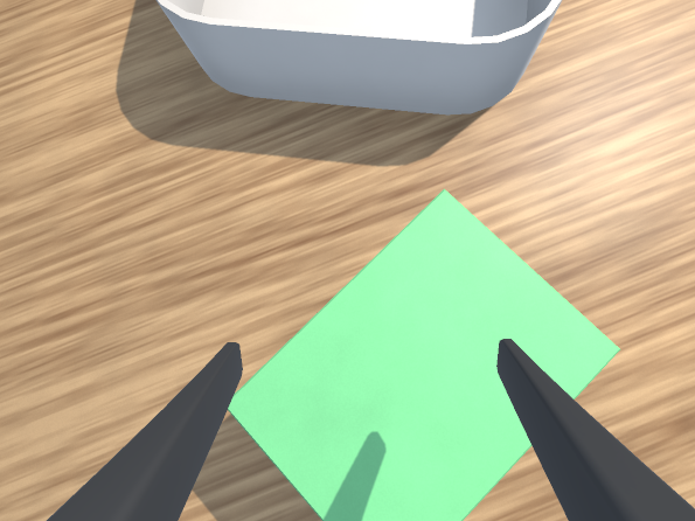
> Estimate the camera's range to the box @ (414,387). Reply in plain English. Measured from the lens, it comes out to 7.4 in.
The z-distance from the camera to the box @ (414,387) is 7.4 in.
